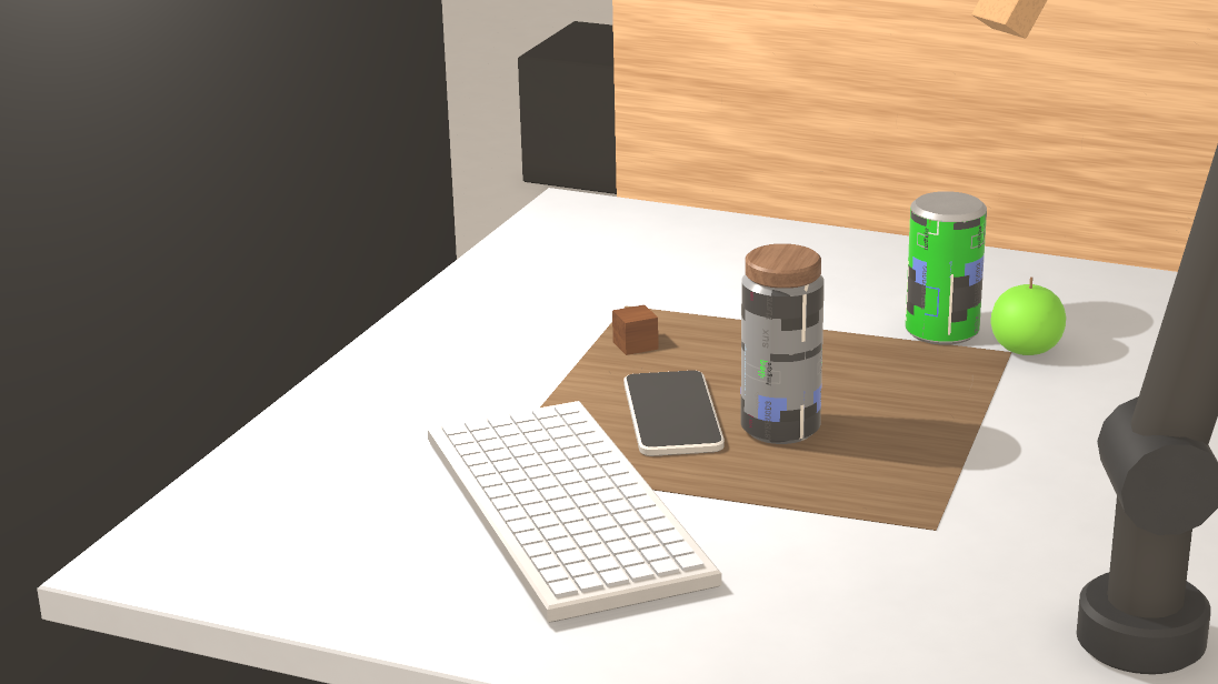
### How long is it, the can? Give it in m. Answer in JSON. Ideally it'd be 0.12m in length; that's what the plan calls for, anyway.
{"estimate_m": 0.13}

